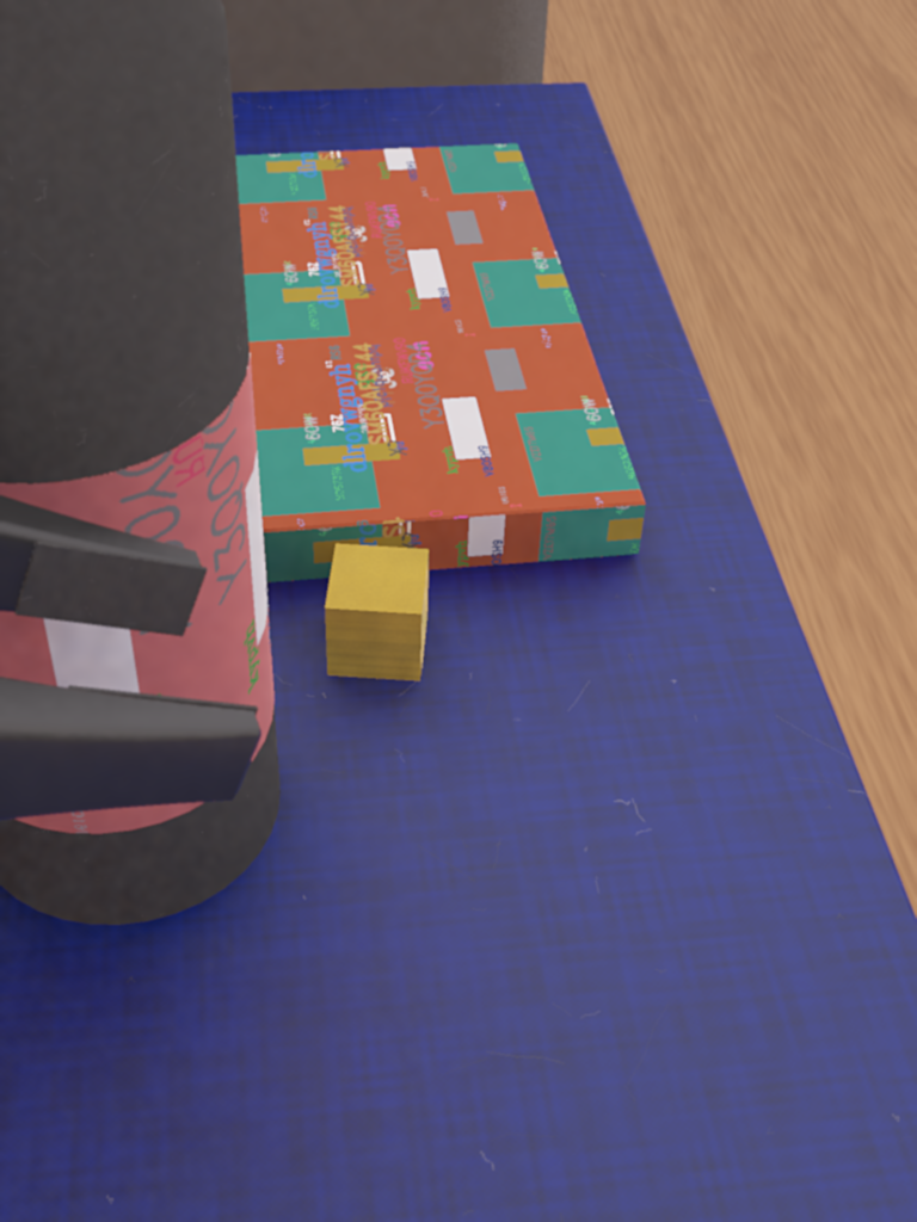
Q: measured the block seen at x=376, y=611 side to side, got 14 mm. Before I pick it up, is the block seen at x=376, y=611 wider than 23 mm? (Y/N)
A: N
